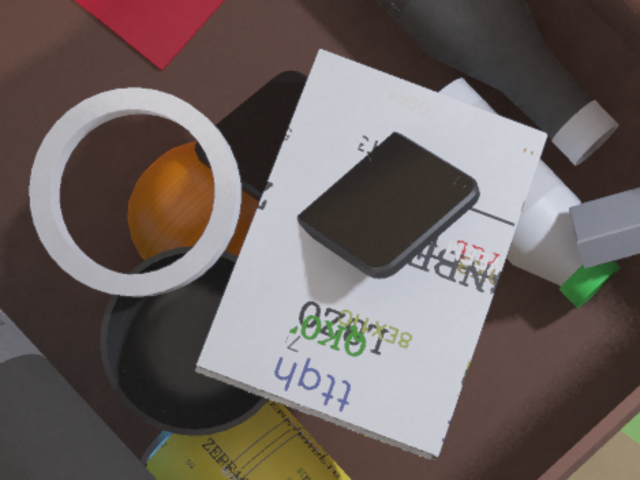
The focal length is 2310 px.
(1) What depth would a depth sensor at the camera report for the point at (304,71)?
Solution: approx. 1211 mm
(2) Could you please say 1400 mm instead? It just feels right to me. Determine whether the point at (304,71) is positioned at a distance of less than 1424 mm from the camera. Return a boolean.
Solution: true
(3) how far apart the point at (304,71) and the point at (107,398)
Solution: approx. 200 mm
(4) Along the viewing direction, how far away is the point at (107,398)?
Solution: approx. 1174 mm
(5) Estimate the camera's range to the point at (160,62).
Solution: approx. 1210 mm
